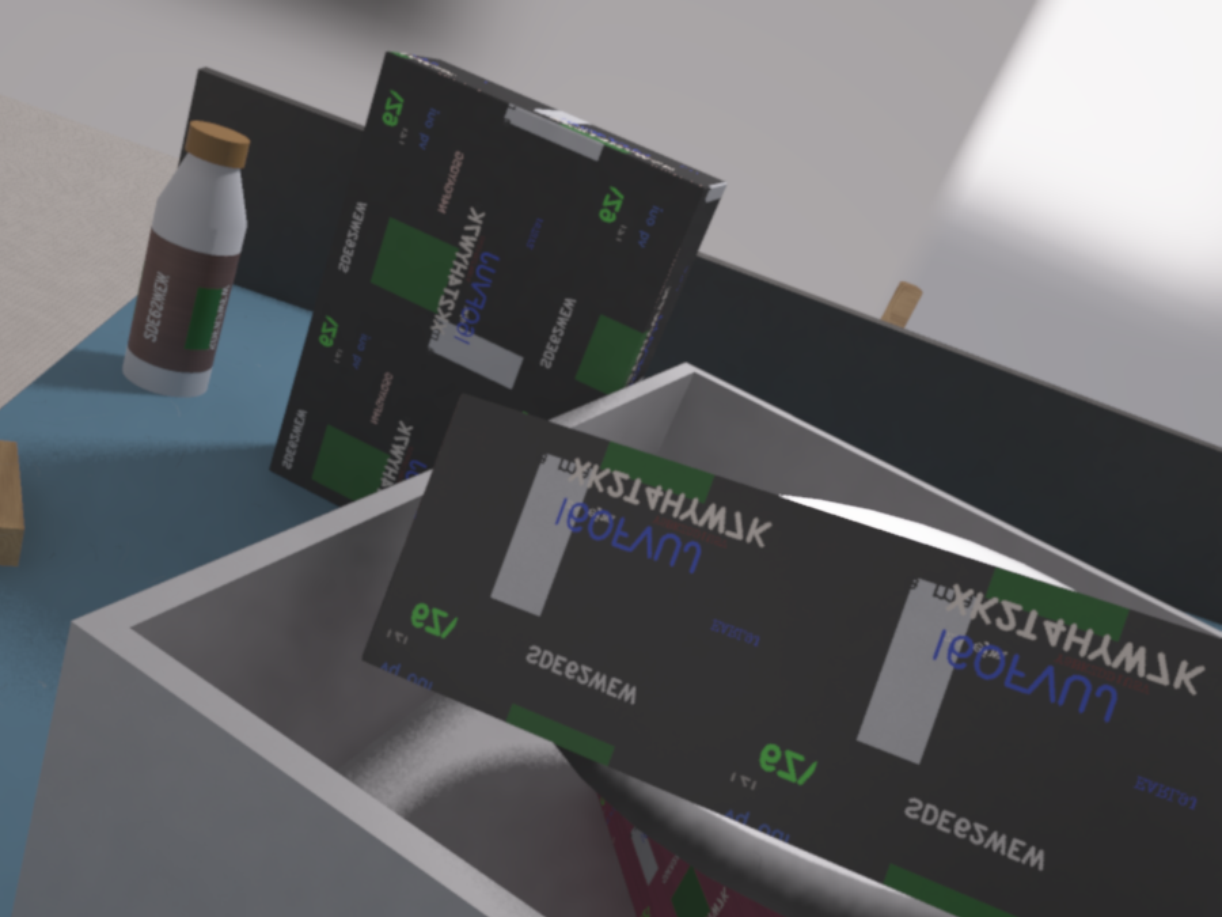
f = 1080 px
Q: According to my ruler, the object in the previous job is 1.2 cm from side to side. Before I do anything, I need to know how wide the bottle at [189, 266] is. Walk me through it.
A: Distance from the camera ~ 56.7 cm
Edges: (147, 250), (235, 269)
Size in the image = sqrt((235 - 147)**2 + (269 - 250)**2) = 90 px
Real size = distance from the camera * size in the image / focal length = 56.7 * 90 / 1080 = 4.7 cm
